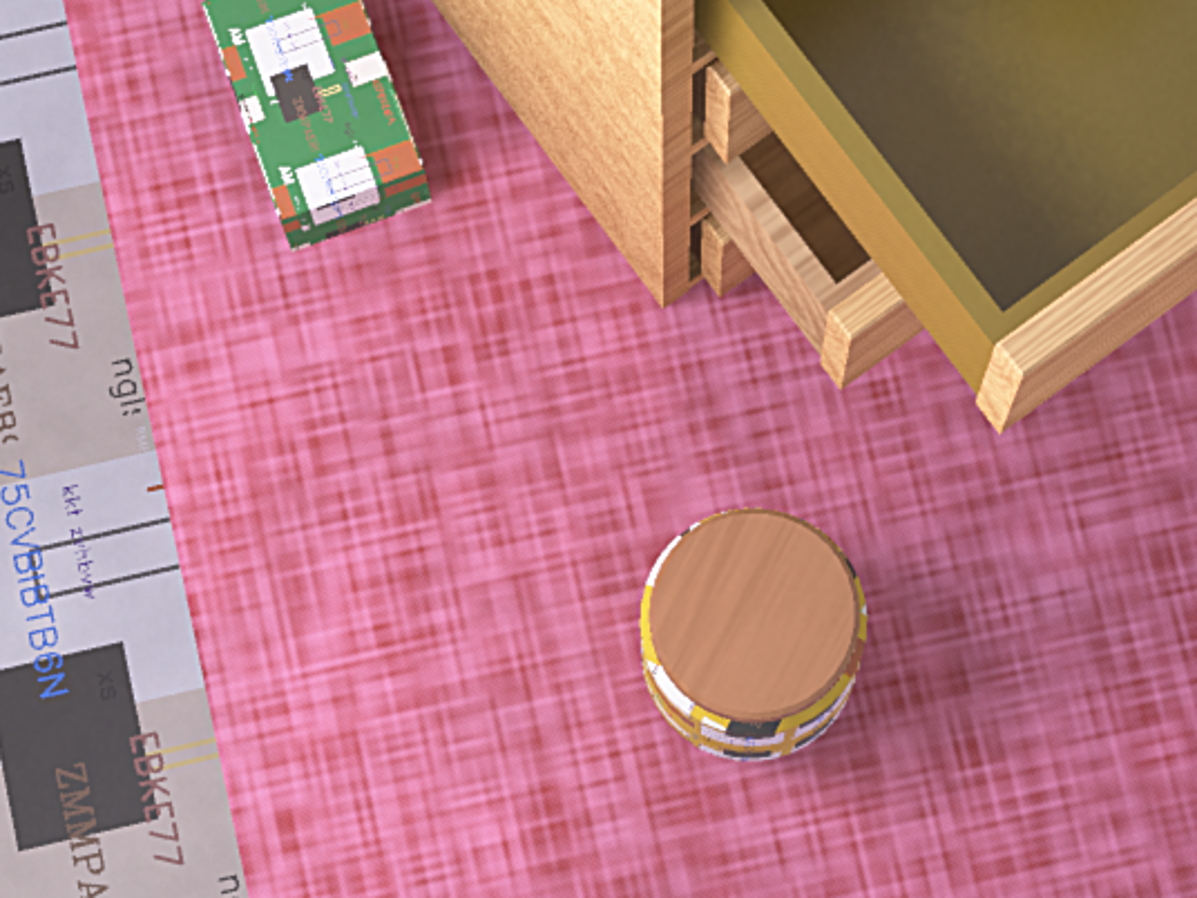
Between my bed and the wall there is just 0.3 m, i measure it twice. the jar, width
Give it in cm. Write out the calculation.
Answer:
Depth ≈ 153.2 cm
Edge pixels: (642, 634), (865, 634)
Size in pixels = 865 − 642 = 223 px
Focal length ≈ 4430 px
Physical size = depth × size in pixels ÷ focal length = 153.2 × 223 ÷ 4430 = 7.7 cm
